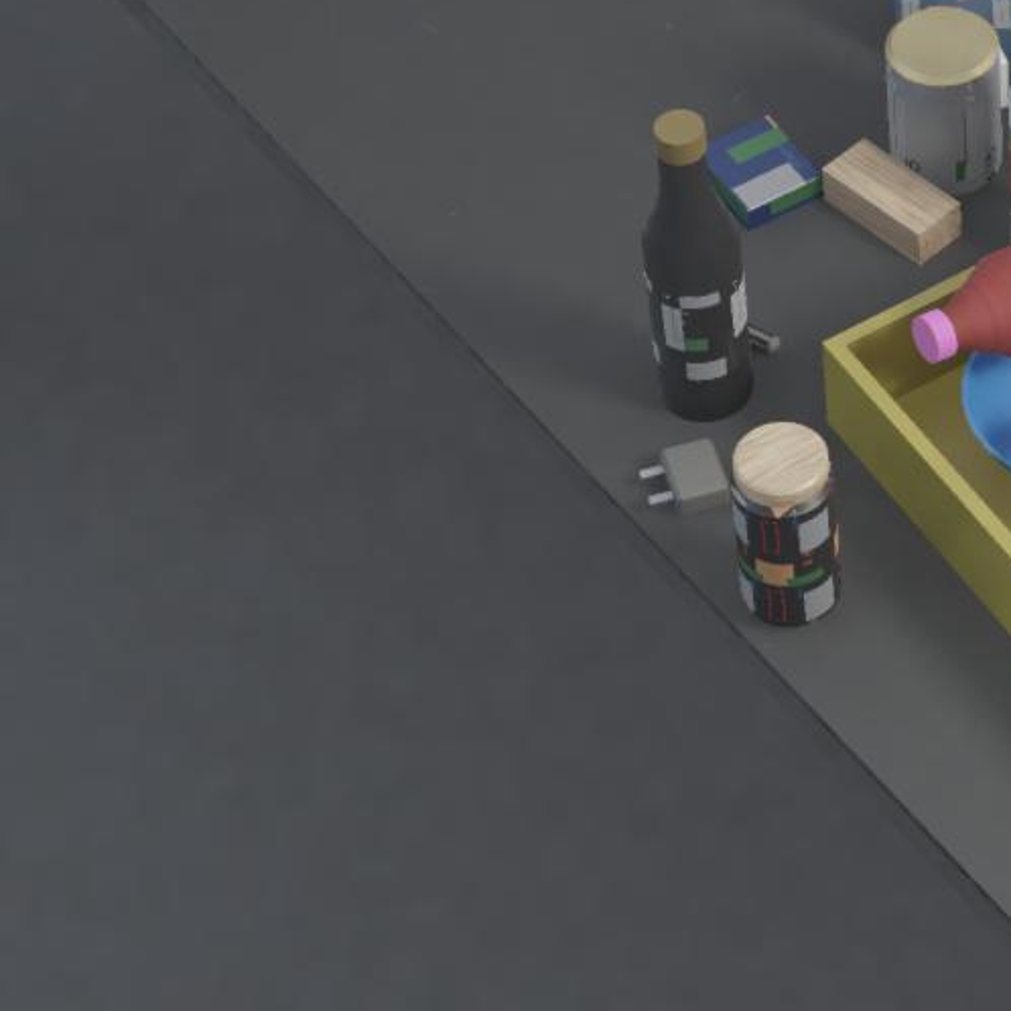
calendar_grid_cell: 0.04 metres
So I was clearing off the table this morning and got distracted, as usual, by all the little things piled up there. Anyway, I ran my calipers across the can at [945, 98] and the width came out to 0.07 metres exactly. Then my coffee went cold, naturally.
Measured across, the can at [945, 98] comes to 0.07 metres.
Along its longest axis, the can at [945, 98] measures 0.12 metres.
